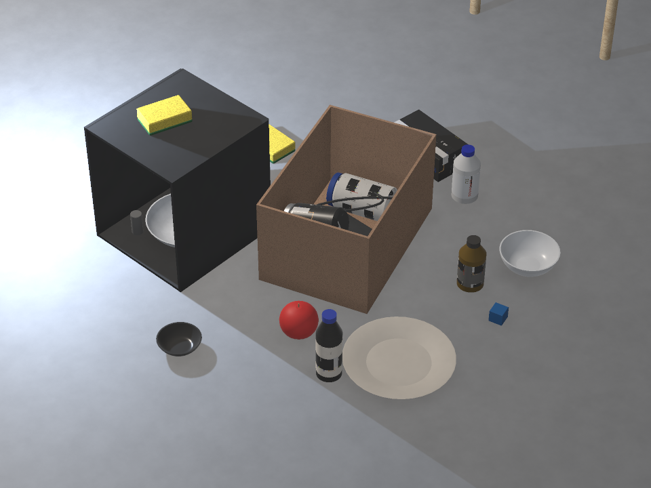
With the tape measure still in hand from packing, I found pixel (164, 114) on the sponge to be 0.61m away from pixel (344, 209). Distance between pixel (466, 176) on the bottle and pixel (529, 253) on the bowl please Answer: ~0.32m.
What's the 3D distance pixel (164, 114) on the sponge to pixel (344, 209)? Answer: 0.61m.
